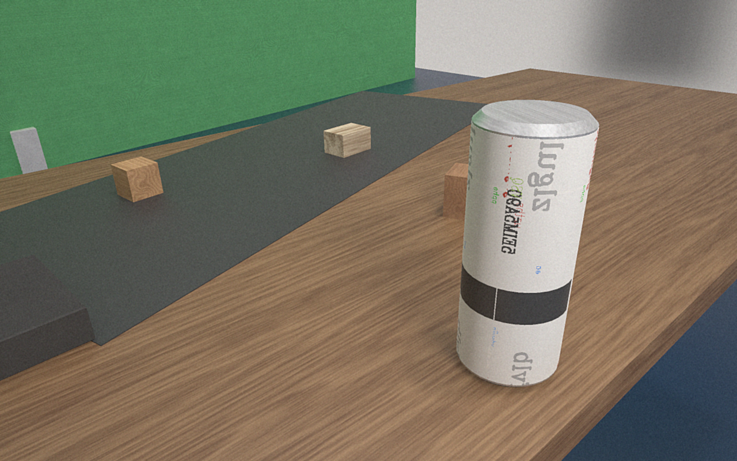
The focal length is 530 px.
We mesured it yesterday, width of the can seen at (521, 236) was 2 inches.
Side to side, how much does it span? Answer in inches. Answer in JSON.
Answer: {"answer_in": 2}
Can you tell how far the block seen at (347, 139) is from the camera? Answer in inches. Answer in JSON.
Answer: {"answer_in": 23.8}
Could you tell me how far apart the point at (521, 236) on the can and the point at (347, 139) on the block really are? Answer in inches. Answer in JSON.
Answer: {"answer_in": 15.8}
